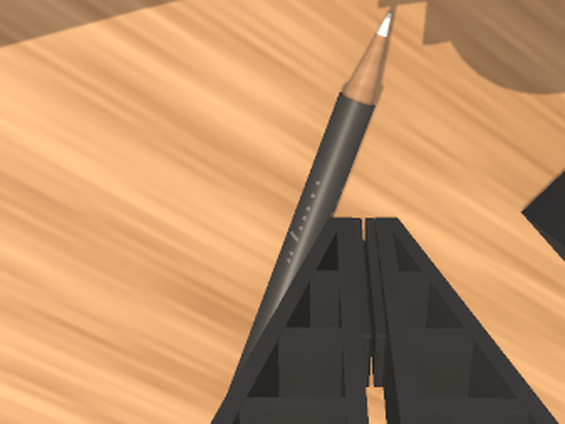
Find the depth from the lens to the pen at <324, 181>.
The camera is 240 mm from the pen at <324, 181>.
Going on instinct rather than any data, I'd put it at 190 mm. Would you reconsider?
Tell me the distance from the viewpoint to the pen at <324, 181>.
240 mm, roughly.
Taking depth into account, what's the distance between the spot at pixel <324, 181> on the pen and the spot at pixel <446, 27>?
The distance is about 51 mm.
